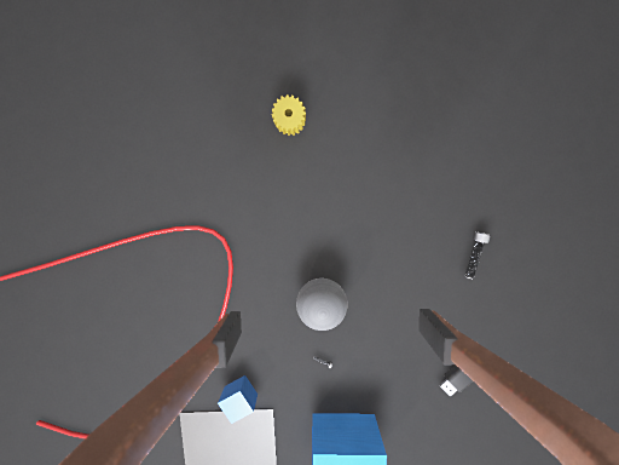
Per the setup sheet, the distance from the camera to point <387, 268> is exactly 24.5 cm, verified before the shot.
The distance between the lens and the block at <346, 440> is 23.6 cm.
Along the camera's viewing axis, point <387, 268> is 24.5 cm out.
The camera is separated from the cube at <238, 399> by 23.8 cm.
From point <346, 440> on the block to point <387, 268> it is 13.8 cm.
